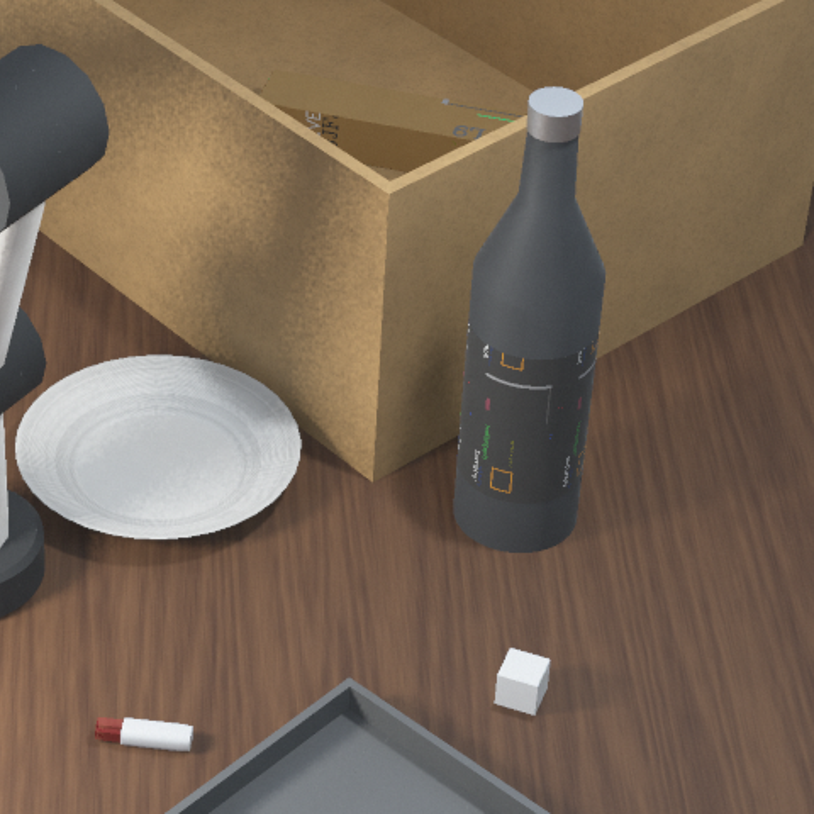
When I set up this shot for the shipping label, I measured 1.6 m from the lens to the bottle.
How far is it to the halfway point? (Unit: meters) 0.8 m
